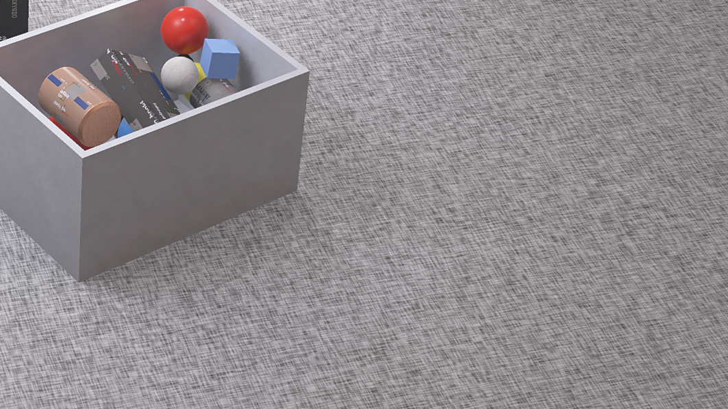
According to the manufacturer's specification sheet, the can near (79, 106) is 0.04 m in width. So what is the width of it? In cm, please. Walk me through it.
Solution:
True span ≈ 4.0 cm (as stated)
Answer: 4.0 cm
